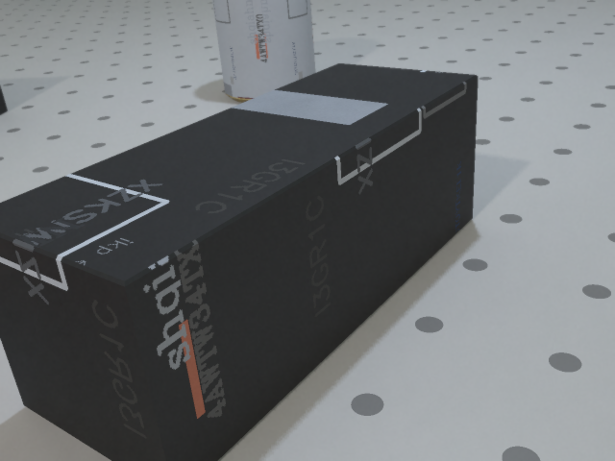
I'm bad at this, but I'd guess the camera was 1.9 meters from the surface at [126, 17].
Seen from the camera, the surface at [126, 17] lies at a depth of 0.972 meters.
